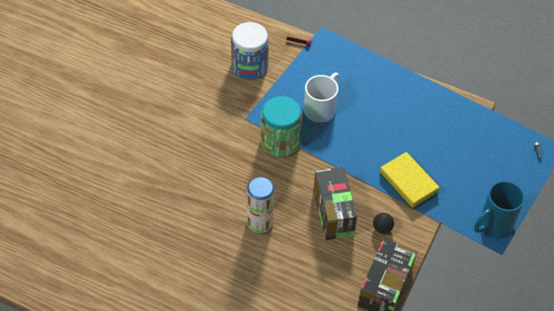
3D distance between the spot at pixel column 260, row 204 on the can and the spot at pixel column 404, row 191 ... 0.3 meters.
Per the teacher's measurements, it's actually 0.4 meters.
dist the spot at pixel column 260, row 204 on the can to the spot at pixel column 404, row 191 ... 0.4 meters.
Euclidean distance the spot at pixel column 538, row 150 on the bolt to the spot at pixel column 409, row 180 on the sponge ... 0.4 meters.
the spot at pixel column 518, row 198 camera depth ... 2.6 meters.
